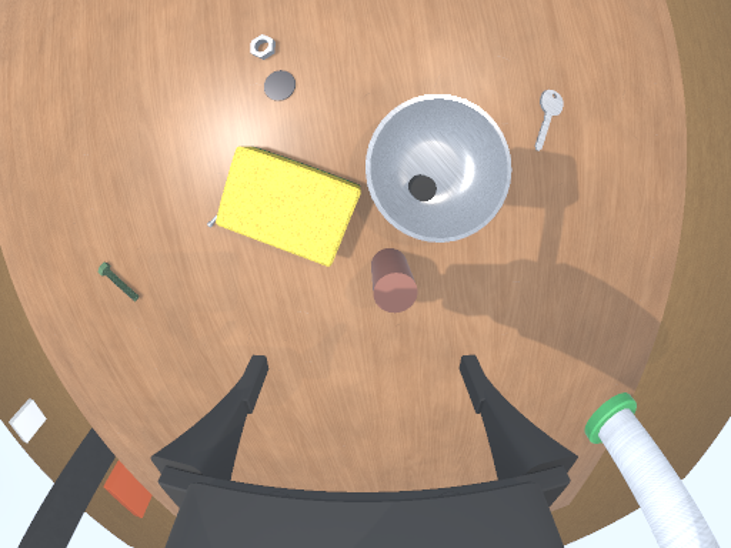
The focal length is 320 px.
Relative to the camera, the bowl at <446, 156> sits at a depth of 21 centimeters.
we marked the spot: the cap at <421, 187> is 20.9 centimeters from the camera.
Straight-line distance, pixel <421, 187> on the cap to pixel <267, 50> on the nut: 15 centimeters.
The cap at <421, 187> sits 20.9 centimeters from the camera.
